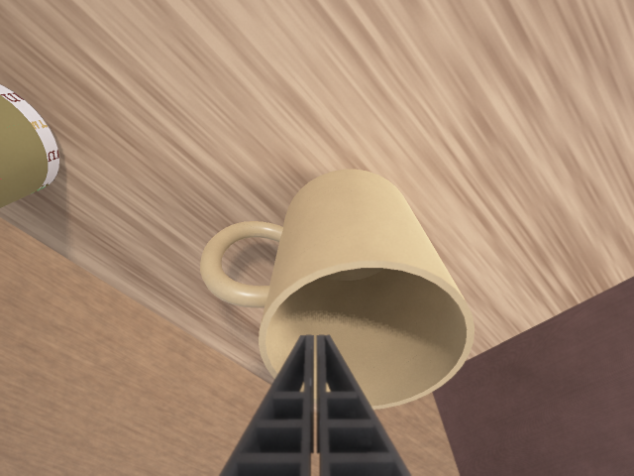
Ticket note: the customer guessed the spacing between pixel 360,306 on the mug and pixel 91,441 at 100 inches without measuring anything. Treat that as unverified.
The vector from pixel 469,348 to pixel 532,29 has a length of 6 inches.
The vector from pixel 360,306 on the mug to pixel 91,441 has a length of 110 inches.
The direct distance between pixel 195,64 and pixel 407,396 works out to 8 inches.
